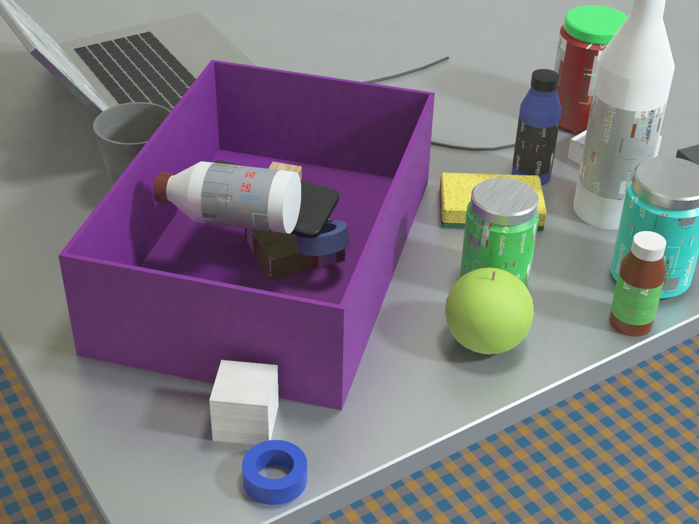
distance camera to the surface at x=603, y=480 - 82.3 in.
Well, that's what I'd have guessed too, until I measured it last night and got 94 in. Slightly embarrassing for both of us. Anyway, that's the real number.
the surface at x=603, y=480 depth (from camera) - 94 in.
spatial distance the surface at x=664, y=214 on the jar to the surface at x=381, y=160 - 15.8 in.
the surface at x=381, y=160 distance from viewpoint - 57.1 in.
